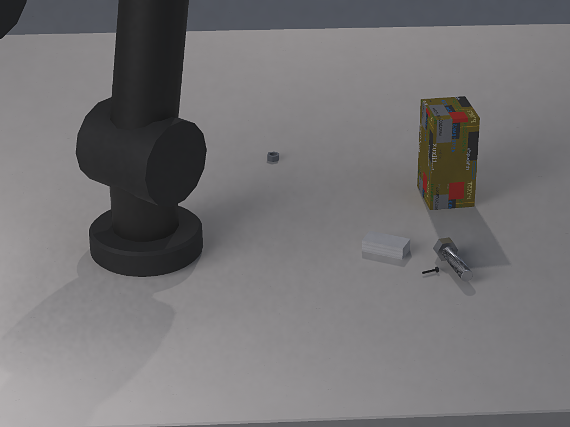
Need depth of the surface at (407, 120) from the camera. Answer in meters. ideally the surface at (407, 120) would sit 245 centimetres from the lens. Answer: 2.19m
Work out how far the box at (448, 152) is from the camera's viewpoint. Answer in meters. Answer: 1.9m
